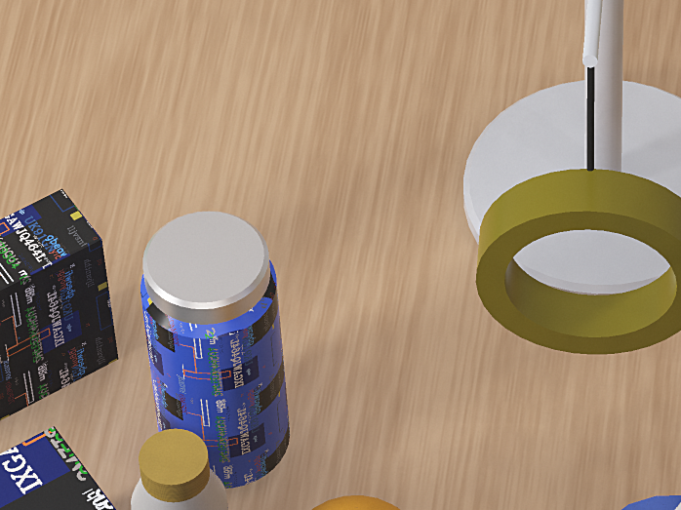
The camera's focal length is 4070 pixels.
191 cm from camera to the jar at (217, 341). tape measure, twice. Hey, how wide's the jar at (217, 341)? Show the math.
Distance from the camera ≈ 191.0 cm (from the question)
Opposite edges: (149, 355), (281, 344)
Size in the image = √((281 - 149)² + (355 - 344)²) = 132 px
True size = distance from the camera × size in the image / focal length = 191.0 × 132 / 4070 = 6.2 cm
